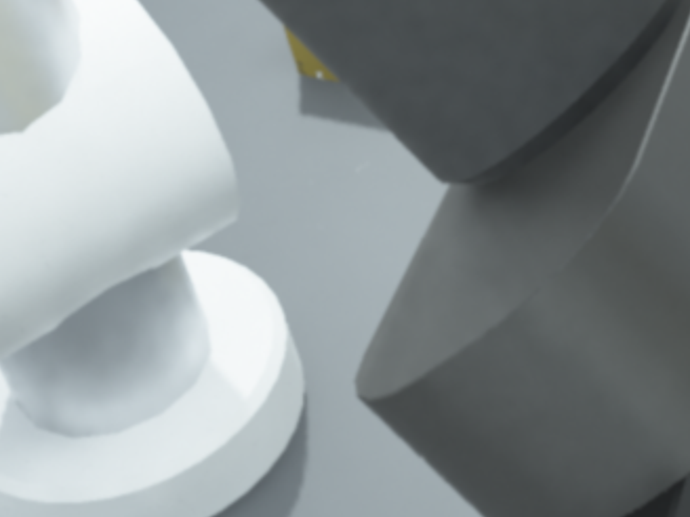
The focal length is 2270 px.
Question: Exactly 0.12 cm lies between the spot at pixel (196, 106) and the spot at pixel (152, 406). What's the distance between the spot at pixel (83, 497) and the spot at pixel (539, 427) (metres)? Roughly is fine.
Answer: approx. 0.6 meters

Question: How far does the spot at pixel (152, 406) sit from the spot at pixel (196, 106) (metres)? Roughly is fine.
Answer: That 0.12 cm doesn't fit this picture. I'd estimate 0.12 meters.

